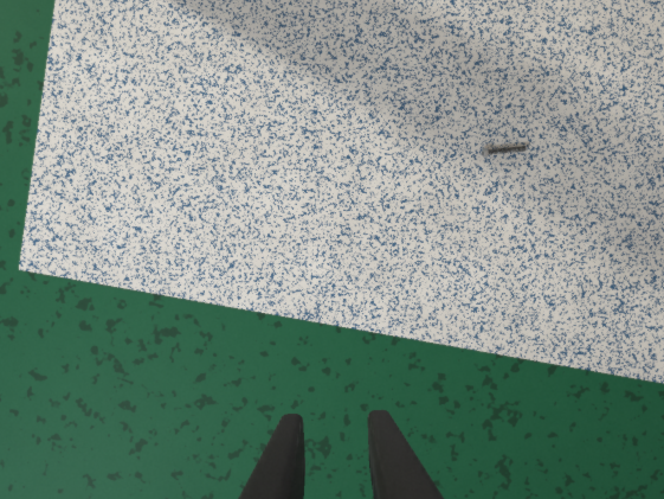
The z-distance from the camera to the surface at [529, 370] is 39.2 cm.
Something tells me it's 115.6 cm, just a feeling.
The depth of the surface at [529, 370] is 39.2 cm.
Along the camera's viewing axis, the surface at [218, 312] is 38.8 cm out.
